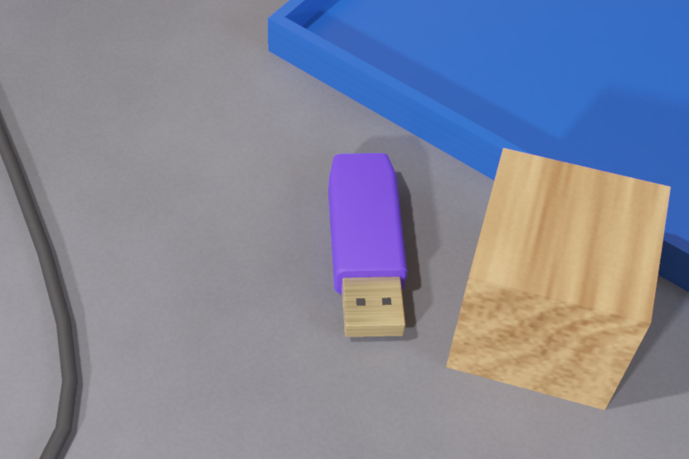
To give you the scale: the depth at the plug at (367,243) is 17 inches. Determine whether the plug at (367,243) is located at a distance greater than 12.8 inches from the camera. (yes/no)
Yes.
